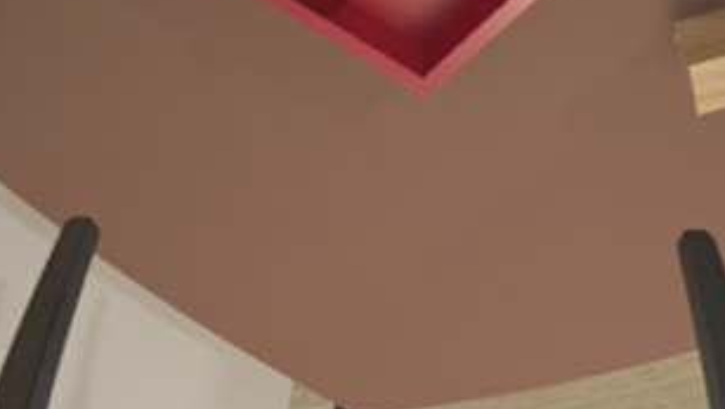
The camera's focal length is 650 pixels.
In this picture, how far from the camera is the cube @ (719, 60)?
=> ~24.2 centimeters
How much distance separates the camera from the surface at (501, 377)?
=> ~59.8 centimeters
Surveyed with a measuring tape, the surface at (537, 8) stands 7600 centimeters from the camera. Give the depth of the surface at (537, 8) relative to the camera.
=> About 27 centimeters, going by the photo. Is 7600 centimeters a typo?
